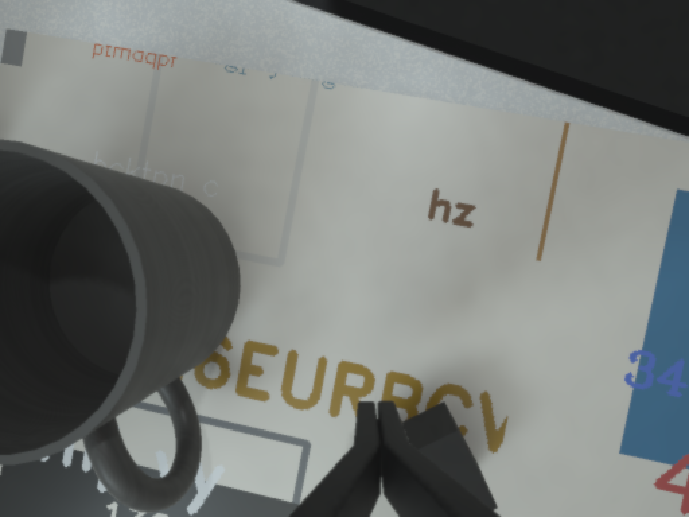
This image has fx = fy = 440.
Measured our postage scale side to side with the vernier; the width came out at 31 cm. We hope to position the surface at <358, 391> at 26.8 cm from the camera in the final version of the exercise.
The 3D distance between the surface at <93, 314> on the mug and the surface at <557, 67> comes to 89 cm.
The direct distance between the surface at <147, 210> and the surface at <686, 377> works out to 22 cm.
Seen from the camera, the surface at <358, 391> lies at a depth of 19.5 cm.
